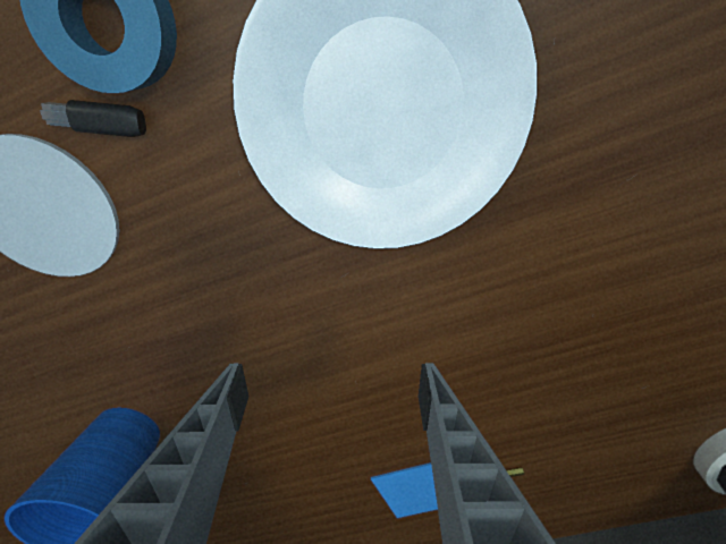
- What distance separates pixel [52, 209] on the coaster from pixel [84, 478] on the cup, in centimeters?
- Roughly 20 centimetres
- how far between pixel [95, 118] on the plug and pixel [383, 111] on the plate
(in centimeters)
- Roughly 17 centimetres
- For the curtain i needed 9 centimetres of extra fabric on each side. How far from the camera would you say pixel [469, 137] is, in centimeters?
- Roughly 24 centimetres
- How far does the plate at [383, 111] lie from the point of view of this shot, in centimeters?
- Roughly 23 centimetres
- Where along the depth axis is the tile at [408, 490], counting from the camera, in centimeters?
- Roughly 42 centimetres
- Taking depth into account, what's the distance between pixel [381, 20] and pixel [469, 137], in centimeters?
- Roughly 8 centimetres
